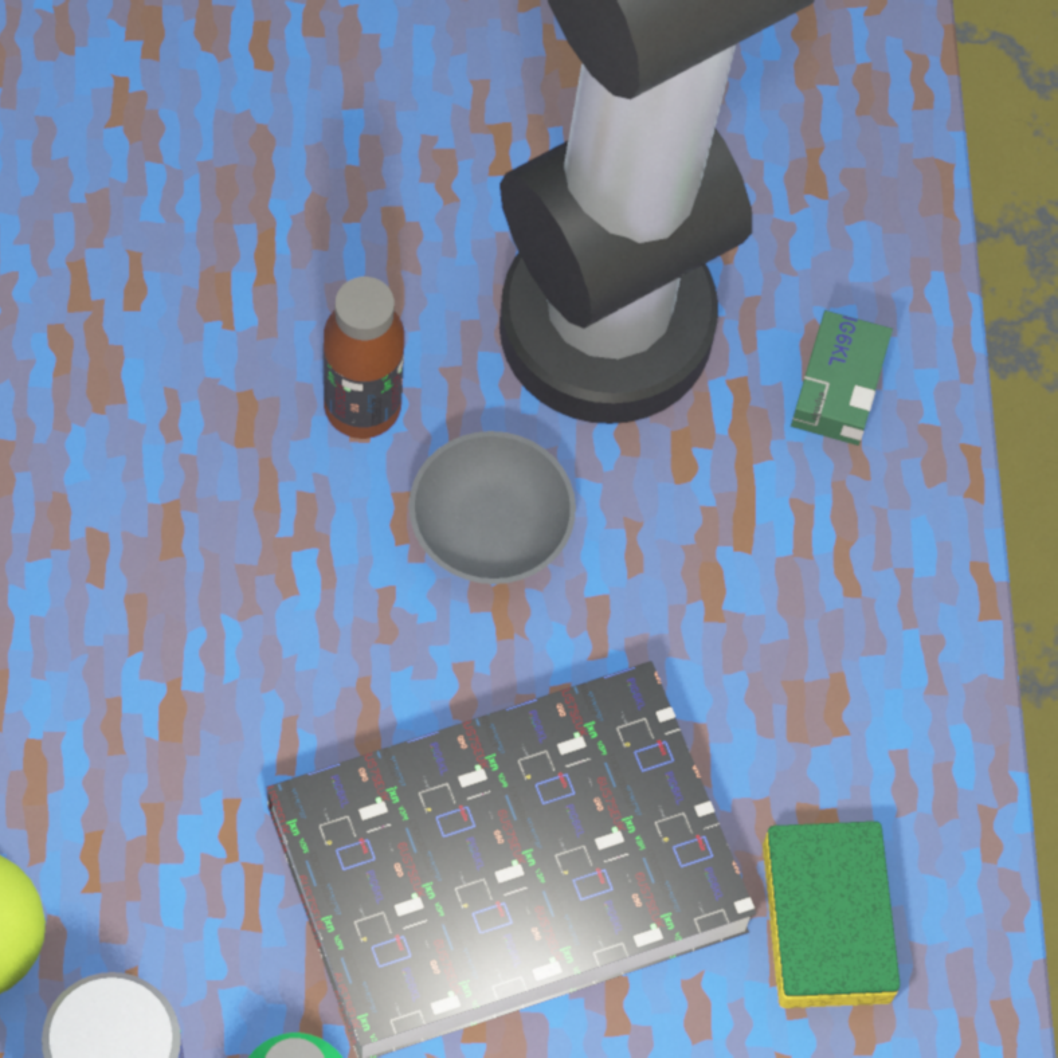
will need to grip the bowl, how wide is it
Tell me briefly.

The span of the bowl from edge to edge is 0.09 m.

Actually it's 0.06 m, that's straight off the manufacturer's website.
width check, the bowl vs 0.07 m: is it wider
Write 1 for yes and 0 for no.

0

